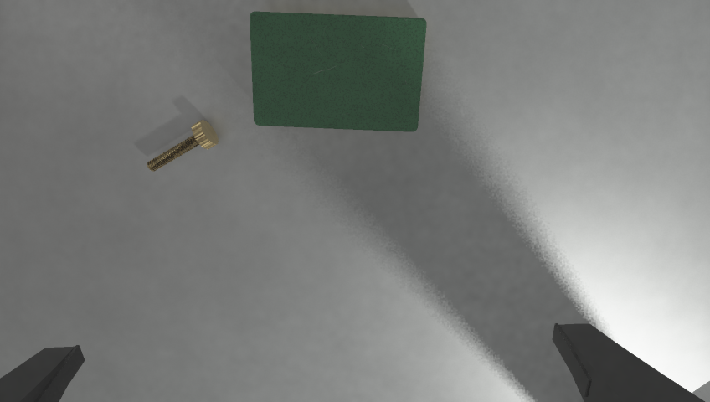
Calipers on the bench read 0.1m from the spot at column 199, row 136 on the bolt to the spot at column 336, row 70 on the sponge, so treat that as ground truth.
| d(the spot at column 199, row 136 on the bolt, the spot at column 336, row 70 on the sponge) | 0.1m |
